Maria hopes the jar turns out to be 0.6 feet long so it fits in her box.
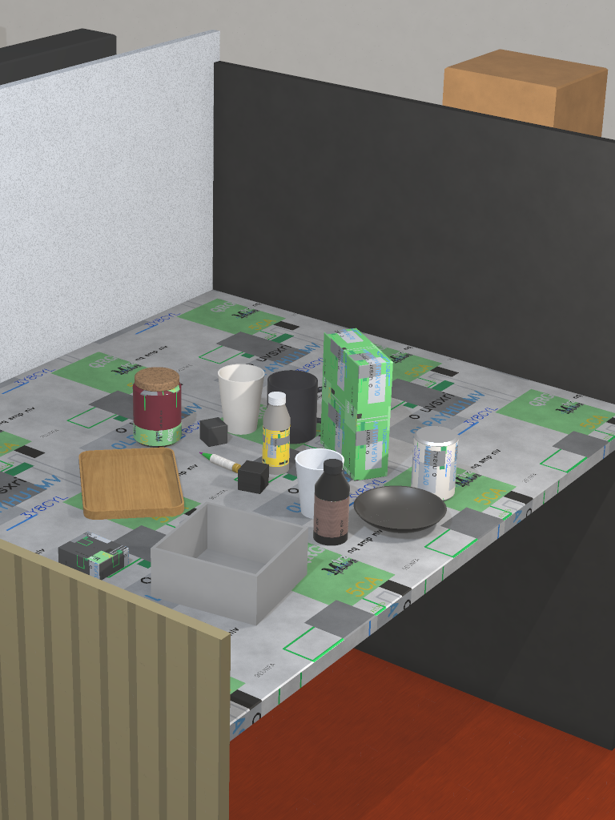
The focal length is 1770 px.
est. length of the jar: 0.5 feet
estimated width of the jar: 0.3 feet
